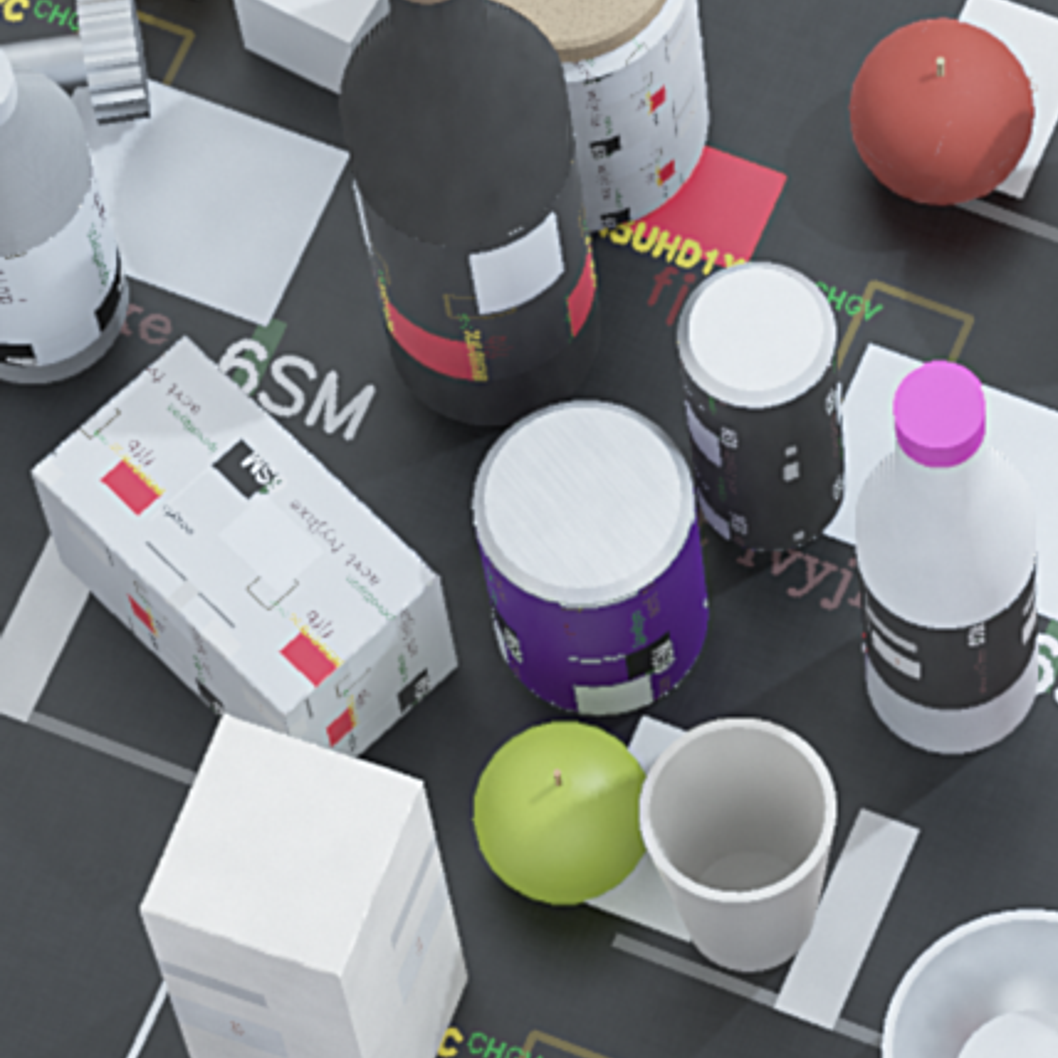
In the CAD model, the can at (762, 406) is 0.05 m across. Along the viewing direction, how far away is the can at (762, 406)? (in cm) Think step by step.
Actual size ≈ 5.0 cm (your figure)
Opposite edges: (687, 414), (840, 399)
Size in the image = √((840 - 687)² + (414 - 399)²) = 154 px
Focal length ≈ 7630 px
Distance = focal length · actual size / size in the image = 7630 · 5.0 / 154 = 247.7 cm
